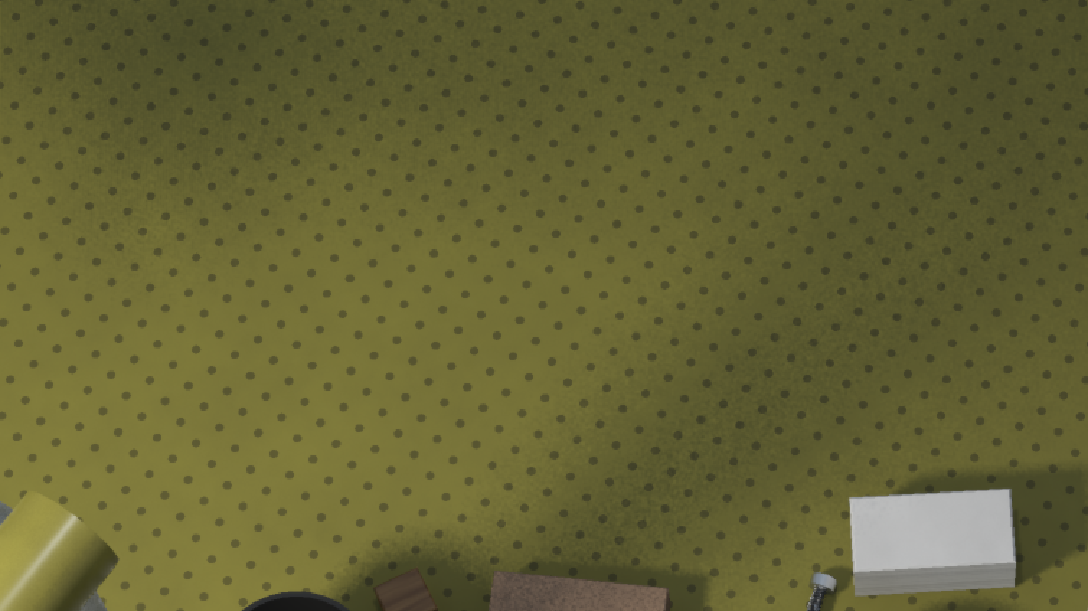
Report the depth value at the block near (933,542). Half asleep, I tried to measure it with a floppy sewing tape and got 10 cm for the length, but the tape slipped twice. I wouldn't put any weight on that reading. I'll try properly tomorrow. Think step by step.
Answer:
Real span ≈ 9.3 cm
Edges: (851, 546), (1014, 537)
Apparent span = sqrt((1014 - 851)^2 + (546 - 537)^2) = 163 px
Focal length ≈ 4400 px
Depth = focal length * real span / apparent span = 4400 * 9.3 / 163 = 251.0 cm
